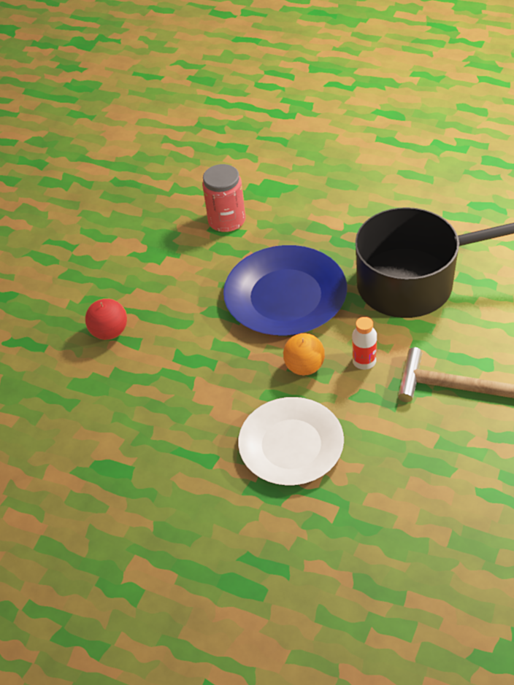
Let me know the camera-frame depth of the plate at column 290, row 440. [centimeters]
172 centimeters
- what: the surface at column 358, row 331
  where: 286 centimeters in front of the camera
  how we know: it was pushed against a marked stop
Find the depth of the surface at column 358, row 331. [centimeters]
286 centimeters
